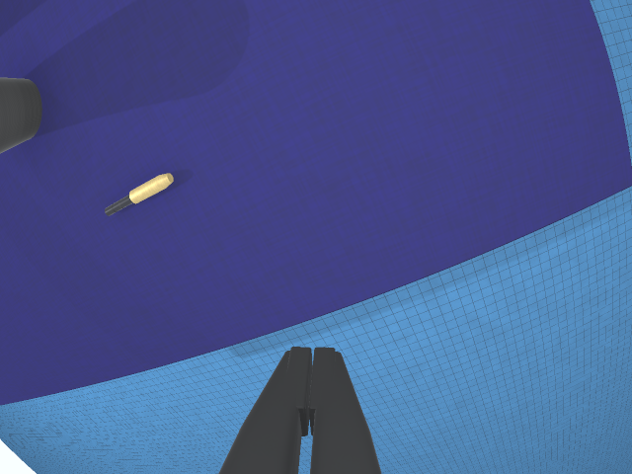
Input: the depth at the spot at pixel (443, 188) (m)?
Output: 0.202m
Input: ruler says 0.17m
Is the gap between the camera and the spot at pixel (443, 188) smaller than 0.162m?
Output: no
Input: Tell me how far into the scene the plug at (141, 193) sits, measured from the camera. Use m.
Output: 0.18m
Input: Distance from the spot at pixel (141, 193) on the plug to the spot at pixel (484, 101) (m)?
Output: 0.184m
